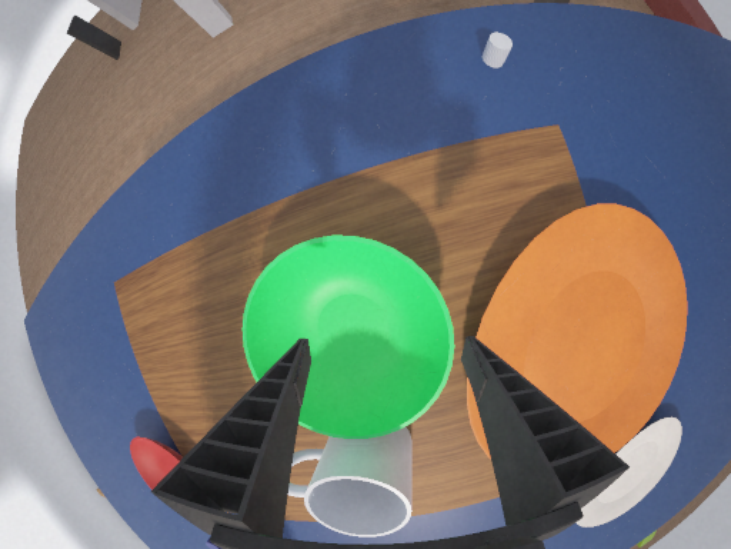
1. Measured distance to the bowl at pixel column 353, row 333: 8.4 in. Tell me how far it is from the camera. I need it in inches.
8.4
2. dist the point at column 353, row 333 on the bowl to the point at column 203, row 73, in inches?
69.9
